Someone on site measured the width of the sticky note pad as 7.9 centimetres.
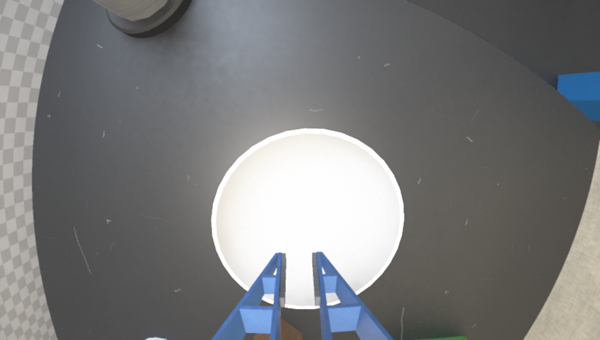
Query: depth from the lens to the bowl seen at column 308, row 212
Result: I'd say 24.3 centimetres.
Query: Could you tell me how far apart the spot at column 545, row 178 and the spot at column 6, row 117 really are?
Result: 81.5 centimetres or so.
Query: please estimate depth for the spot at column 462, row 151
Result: About 24.7 centimetres.
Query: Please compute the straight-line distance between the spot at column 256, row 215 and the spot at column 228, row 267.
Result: Just about 5.4 centimetres.
